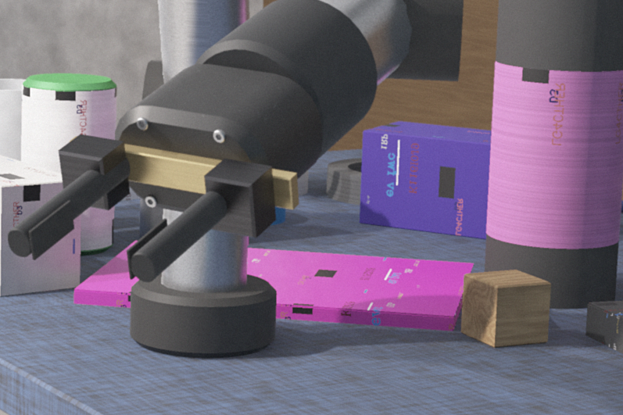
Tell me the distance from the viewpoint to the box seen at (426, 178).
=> 61 in
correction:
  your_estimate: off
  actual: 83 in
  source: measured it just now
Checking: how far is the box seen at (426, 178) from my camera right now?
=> 83 in
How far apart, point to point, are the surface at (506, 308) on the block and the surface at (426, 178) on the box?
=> 19 in
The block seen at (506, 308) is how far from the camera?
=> 64 in
